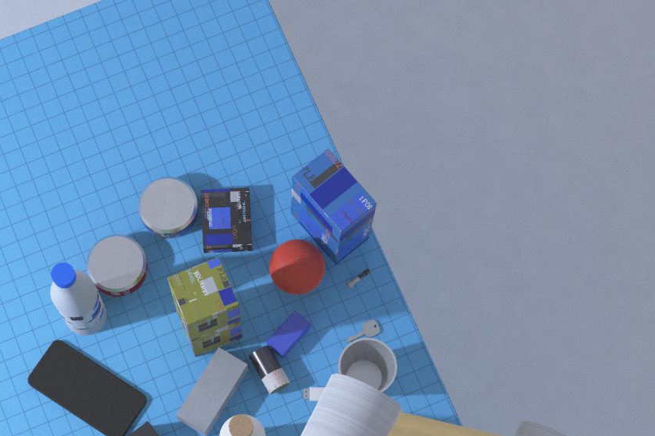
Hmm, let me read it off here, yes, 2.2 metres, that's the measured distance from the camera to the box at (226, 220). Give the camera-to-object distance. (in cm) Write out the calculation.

Depth = 220.0 cm (as stated)
No estimate is needed, so the answer is 220.0 cm.
